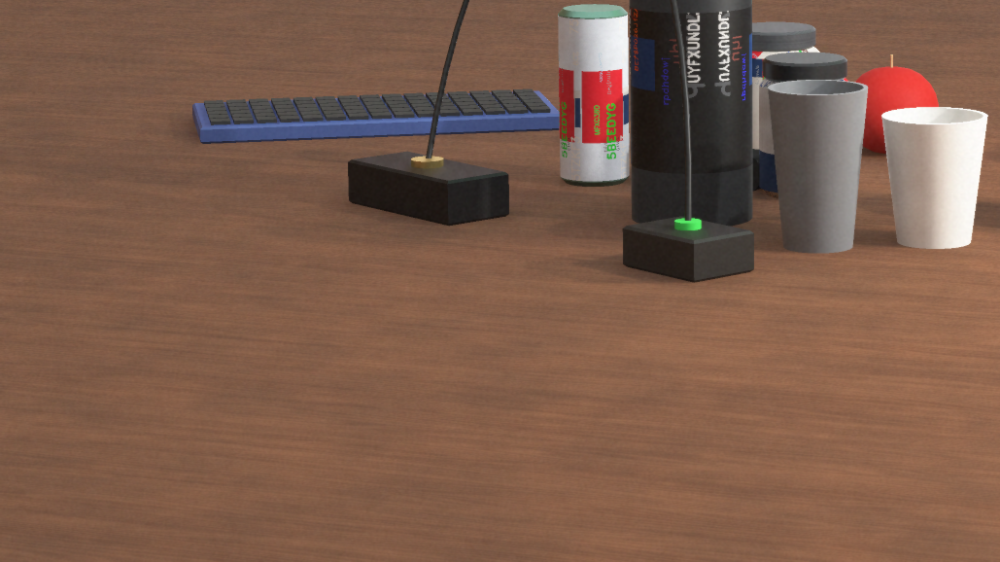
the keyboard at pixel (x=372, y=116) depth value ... 9.5 feet
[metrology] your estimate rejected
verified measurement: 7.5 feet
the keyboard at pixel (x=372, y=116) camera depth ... 7.5 feet
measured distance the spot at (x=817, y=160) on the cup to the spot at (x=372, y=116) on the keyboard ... 1.6 feet
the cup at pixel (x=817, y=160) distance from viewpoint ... 6.2 feet
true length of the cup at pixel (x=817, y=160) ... 0.3 feet
